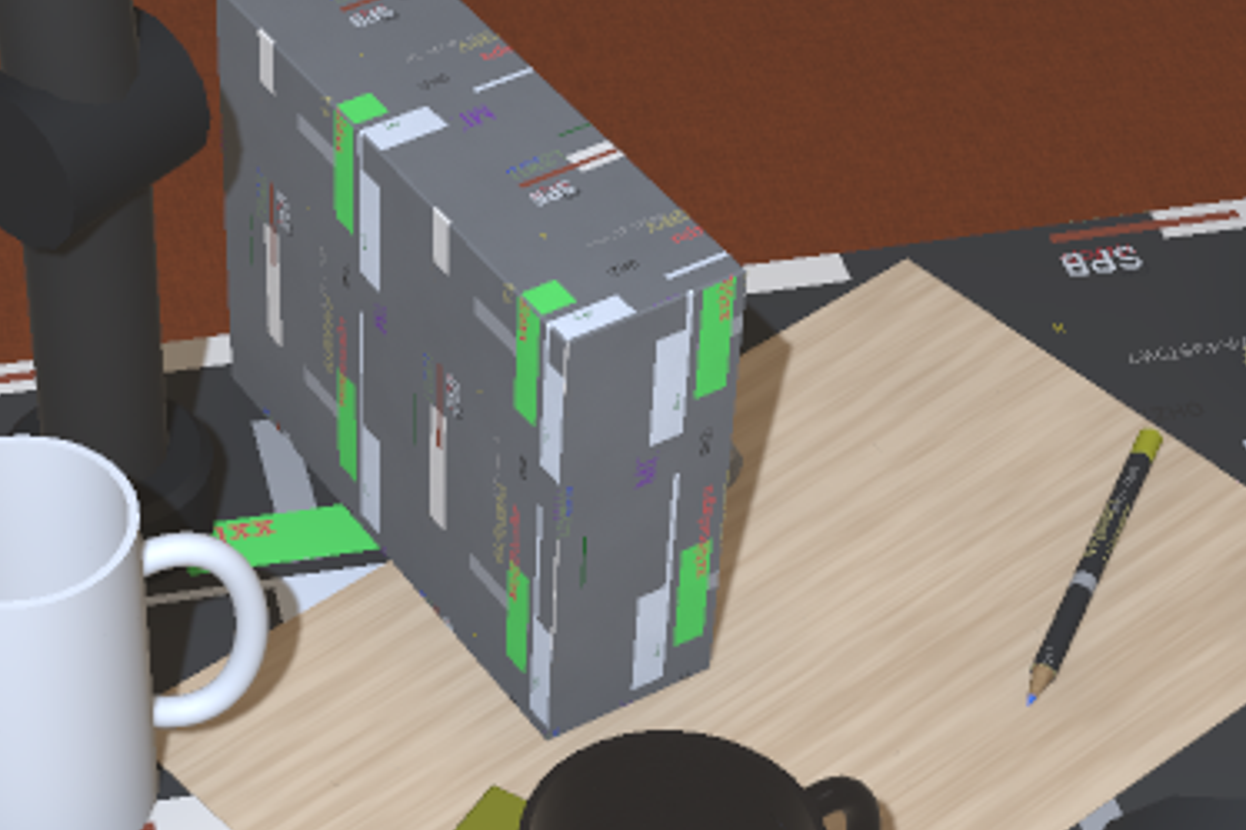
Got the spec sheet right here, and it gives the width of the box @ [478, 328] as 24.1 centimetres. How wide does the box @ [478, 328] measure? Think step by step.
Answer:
Actual span ≈ 24.1 cm (your figure)
There's nothing to calculate: the width is 24.1 cm.
